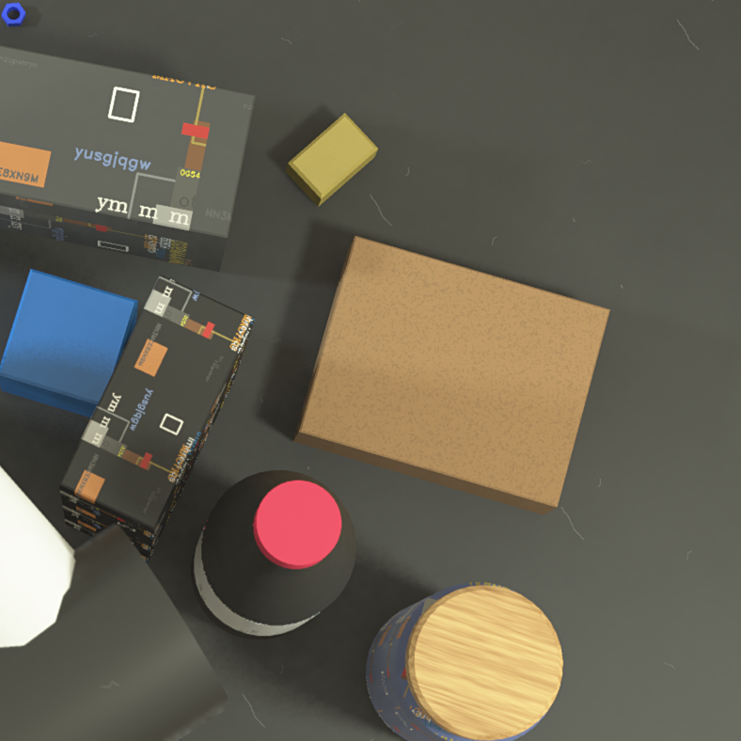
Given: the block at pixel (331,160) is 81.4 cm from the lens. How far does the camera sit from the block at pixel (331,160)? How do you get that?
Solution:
Distance = 81.4 cm (from the question)
Answer: 81.4 cm
